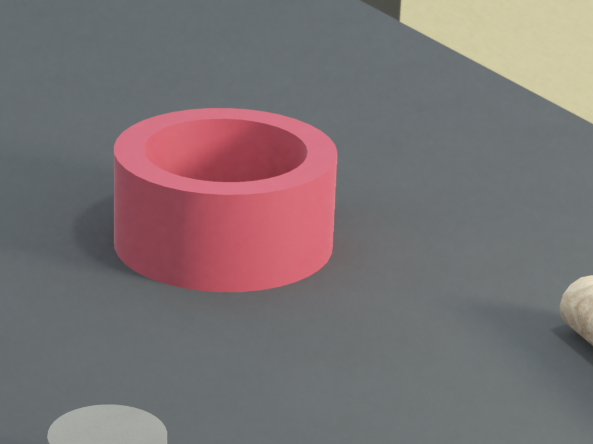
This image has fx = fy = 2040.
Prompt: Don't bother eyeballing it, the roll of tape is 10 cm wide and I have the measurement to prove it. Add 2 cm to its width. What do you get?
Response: 12 cm

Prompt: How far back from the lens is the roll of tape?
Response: 89.2 cm

